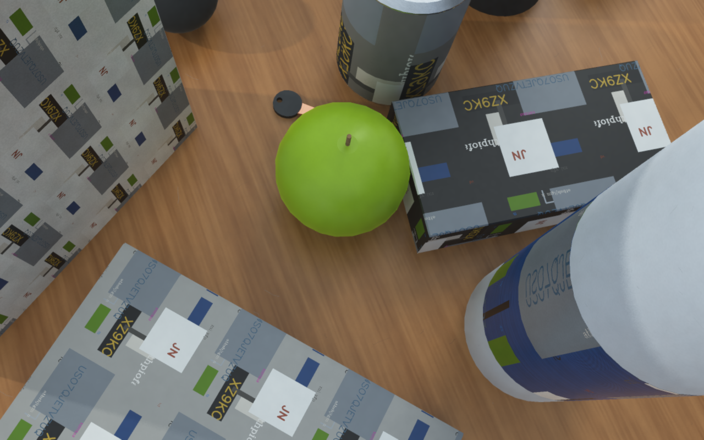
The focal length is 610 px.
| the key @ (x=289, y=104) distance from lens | 41.4 cm |
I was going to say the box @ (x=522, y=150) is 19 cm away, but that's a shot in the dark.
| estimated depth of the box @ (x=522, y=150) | 37.9 cm |
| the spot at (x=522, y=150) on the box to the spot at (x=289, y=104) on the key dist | 15.6 cm |
